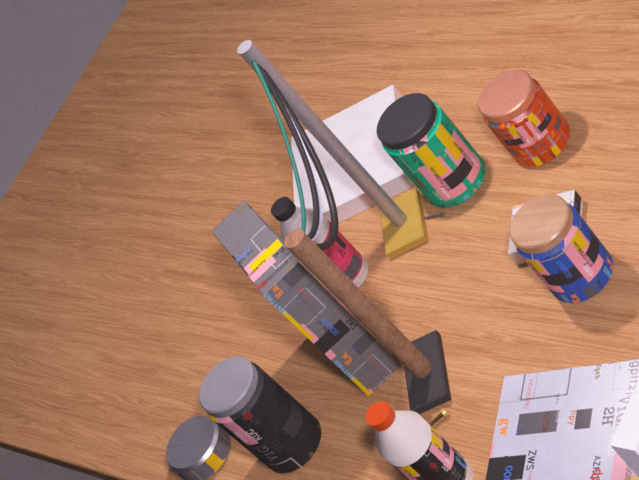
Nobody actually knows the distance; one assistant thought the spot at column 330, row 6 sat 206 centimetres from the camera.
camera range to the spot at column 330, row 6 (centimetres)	250
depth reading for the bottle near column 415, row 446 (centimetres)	171
